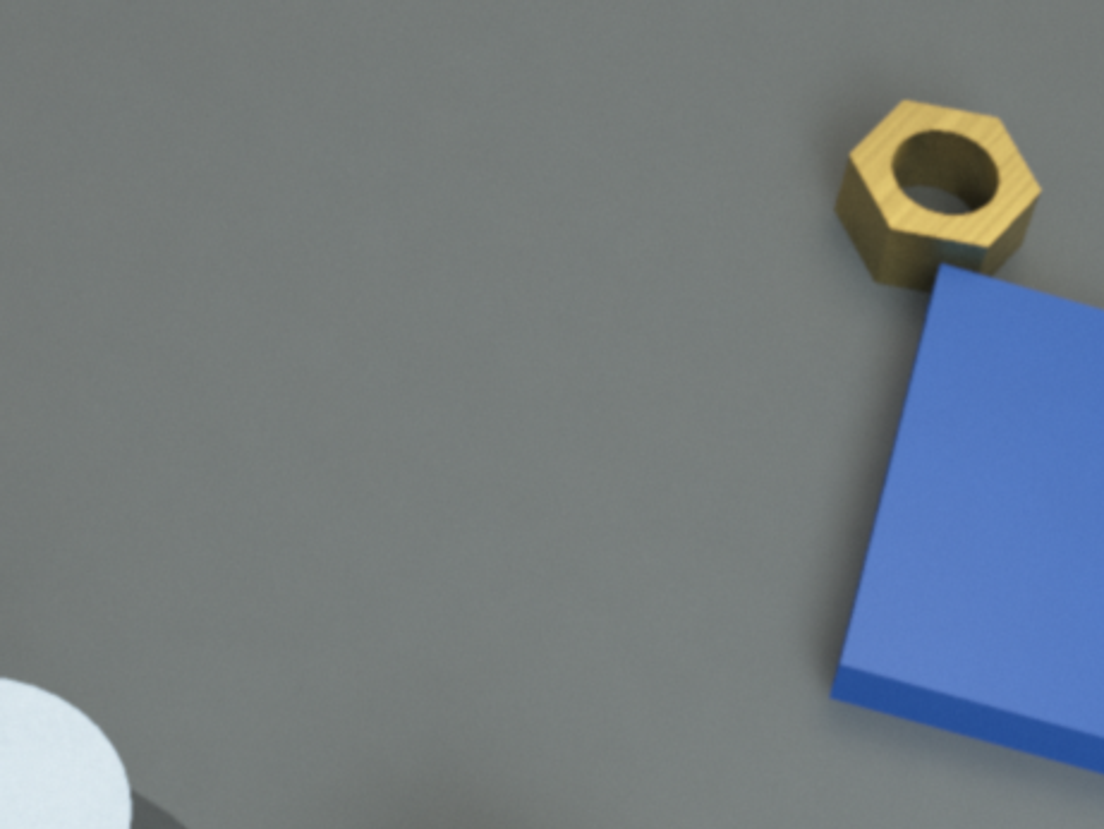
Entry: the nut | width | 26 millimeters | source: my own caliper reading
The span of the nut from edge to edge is 26 millimeters.
